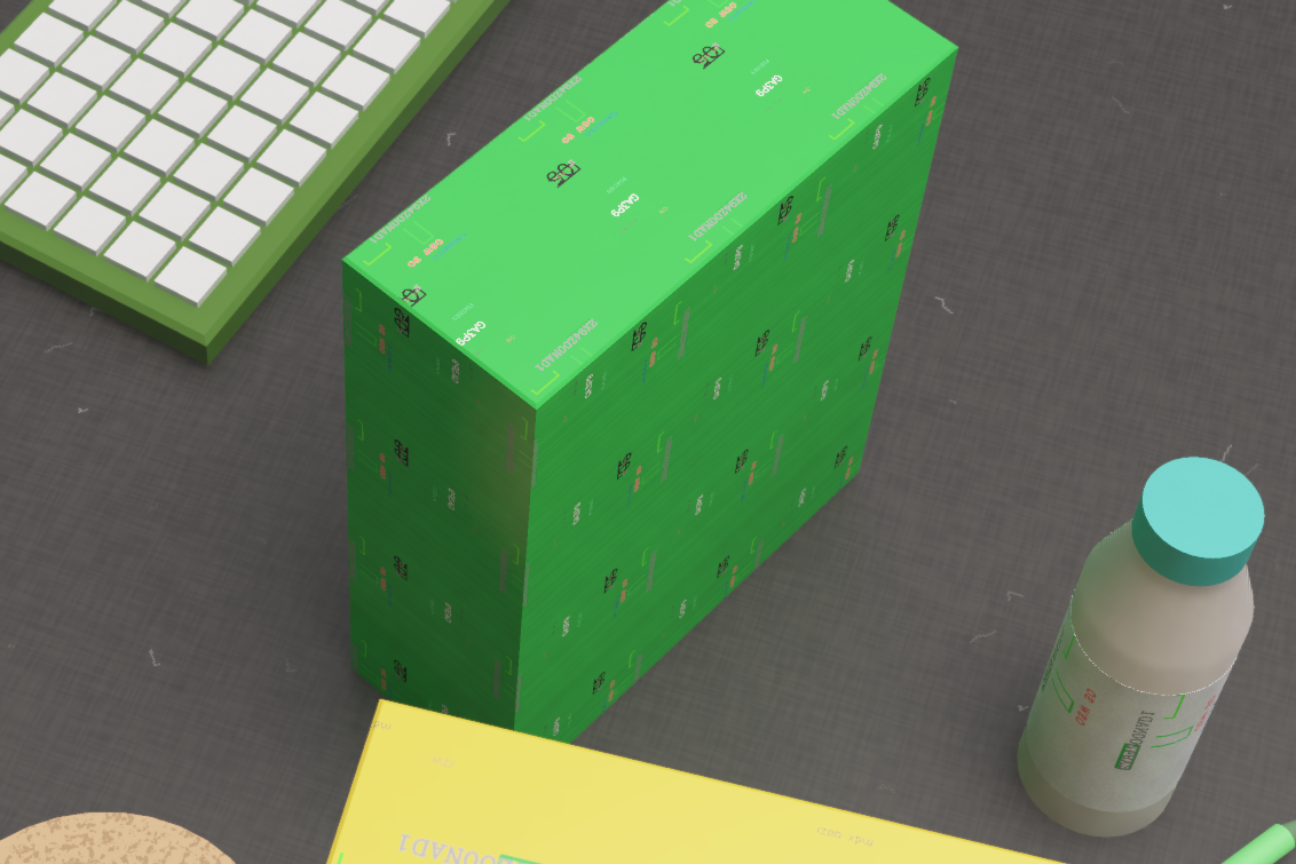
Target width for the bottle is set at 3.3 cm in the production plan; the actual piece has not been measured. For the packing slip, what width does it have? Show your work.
Distance from the camera ~ 75.0 cm
Edges: (1066, 615), (1226, 676)
Apparent size = sqrt((1226 - 1066)**2 + (676 - 615)**2) = 171 px
Focal length ~ 2900 px
True size = distance from the camera * apparent size / focal length = 75.0 * 171 / 2900 = 4.4 cm
